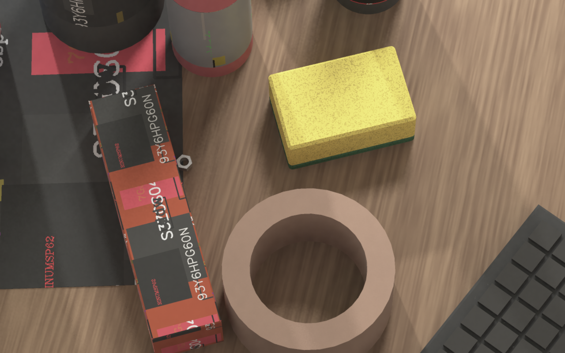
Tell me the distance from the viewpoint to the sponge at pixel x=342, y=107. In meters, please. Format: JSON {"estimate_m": 1.48}
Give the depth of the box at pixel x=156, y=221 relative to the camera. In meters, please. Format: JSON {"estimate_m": 1.45}
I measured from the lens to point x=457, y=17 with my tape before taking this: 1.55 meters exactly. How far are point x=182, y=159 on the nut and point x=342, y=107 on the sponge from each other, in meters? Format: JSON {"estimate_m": 0.12}
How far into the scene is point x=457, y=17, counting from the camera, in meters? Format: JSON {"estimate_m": 1.55}
